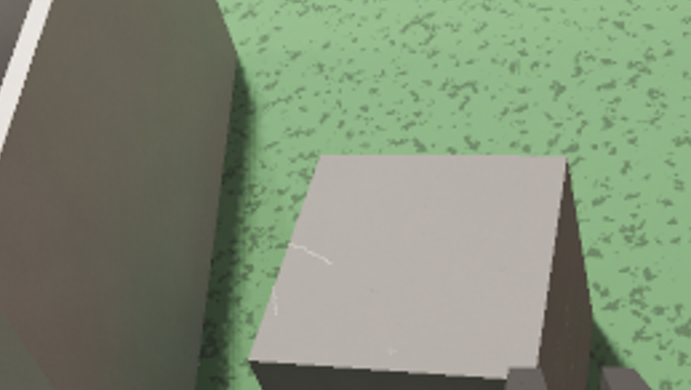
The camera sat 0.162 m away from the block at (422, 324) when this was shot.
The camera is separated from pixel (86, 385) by 0.169 m.
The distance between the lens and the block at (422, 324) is 0.162 m.
